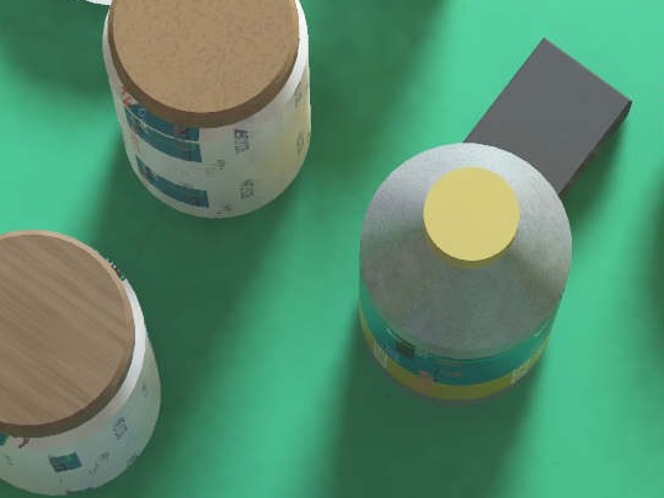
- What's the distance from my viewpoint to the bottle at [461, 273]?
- 112.8 cm
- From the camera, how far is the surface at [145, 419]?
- 121.5 cm
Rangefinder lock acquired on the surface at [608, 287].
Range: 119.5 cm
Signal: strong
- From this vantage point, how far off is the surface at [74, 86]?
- 121 cm
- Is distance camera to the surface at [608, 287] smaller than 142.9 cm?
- Yes
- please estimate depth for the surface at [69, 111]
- 120.8 cm
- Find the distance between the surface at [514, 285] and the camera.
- 107.3 cm
